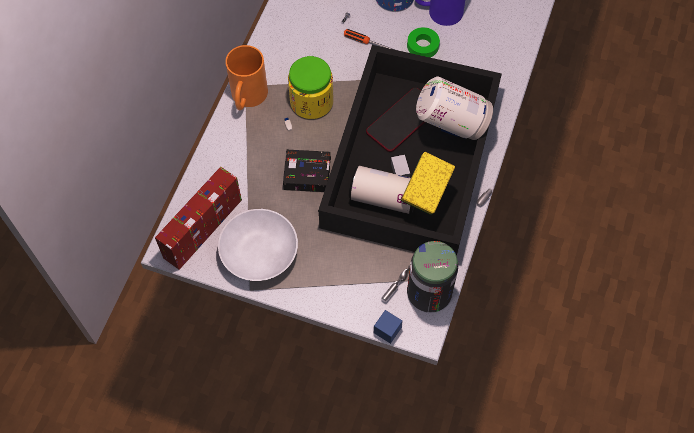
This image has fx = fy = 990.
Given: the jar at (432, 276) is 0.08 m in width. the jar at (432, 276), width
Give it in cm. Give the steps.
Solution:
Actual size = 8.0 cm (given)
So the width is 8.0 cm.
